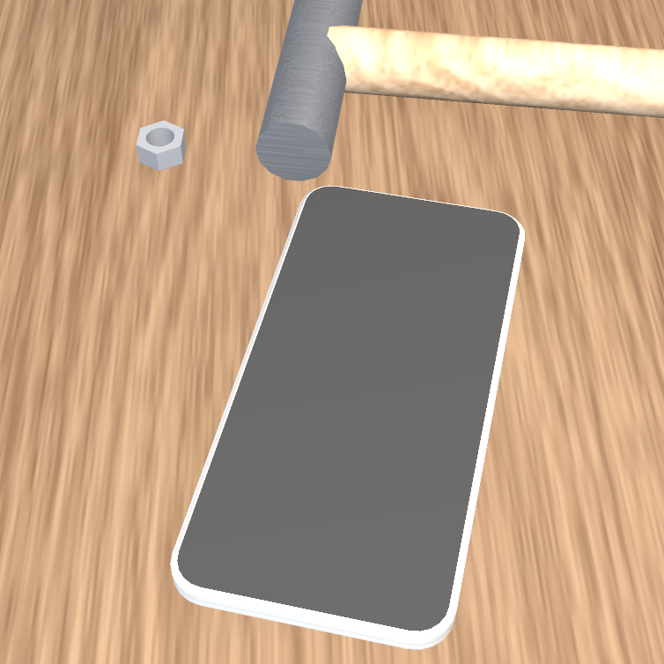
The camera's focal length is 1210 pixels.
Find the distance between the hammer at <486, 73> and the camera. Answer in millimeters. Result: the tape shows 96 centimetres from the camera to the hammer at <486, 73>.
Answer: 960 mm
